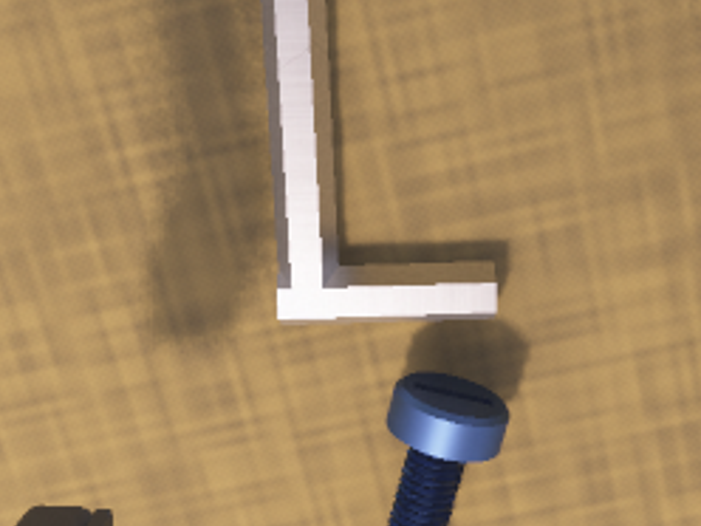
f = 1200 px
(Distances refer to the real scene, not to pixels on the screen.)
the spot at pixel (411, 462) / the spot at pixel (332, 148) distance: 0.041 m
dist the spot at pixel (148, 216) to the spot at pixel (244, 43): 0.025 m
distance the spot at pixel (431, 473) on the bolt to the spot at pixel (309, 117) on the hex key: 0.047 m
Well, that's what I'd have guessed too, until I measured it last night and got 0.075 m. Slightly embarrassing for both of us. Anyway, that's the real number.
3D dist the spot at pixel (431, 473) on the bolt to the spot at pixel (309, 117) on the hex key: 0.075 m
